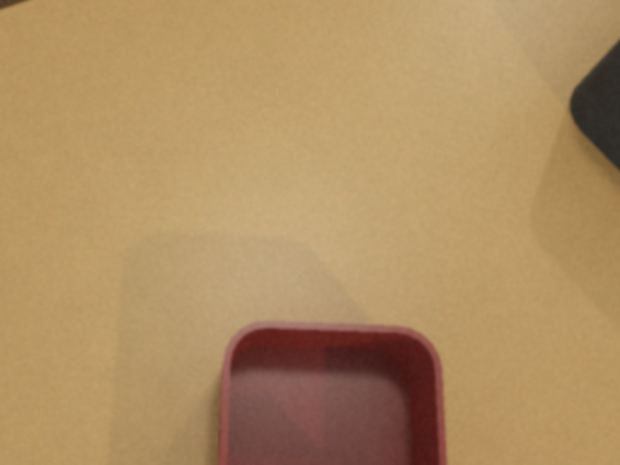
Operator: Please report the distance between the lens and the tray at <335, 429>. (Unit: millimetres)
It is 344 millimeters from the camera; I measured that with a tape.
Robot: 344 millimeters.
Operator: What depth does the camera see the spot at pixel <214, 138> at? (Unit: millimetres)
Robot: 393 millimeters.
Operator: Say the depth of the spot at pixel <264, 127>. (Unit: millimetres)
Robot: 399 millimeters.
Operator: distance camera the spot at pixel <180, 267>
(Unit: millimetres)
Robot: 364 millimeters.
